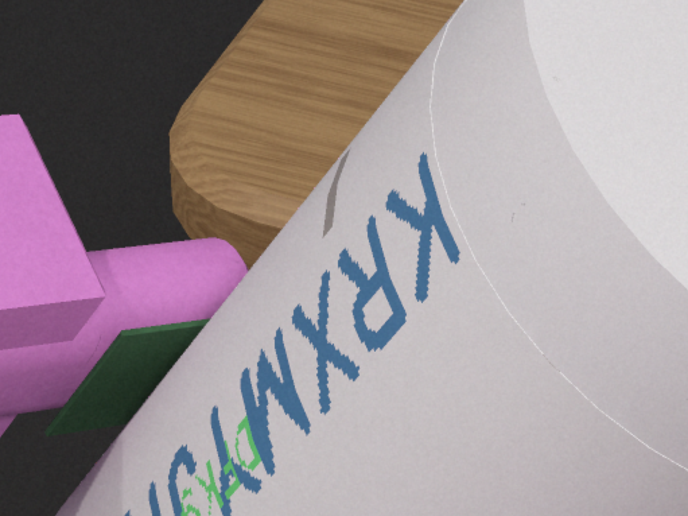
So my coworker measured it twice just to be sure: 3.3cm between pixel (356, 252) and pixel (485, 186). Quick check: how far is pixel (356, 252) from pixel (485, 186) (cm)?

3.3 centimetres

